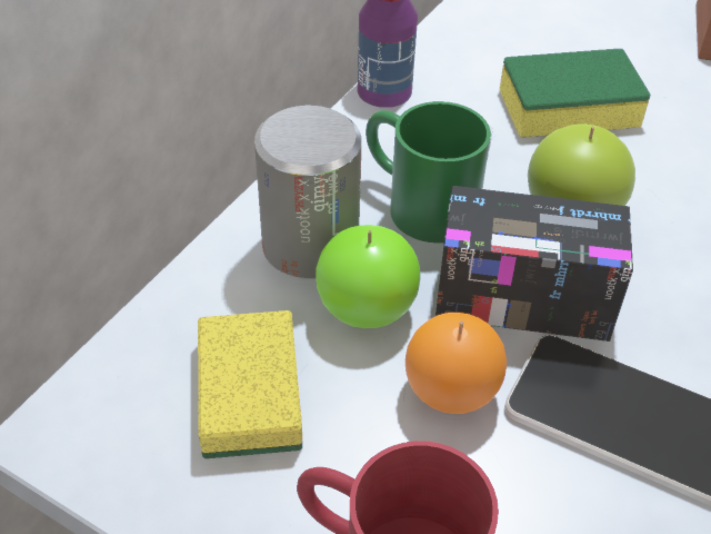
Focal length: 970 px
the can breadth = 71 millimeters.
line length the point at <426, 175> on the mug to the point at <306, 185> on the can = 101 millimeters.
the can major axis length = 126 millimeters.
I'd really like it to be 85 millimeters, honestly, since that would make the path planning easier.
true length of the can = 126 millimeters.
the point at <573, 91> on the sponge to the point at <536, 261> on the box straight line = 249 millimeters.
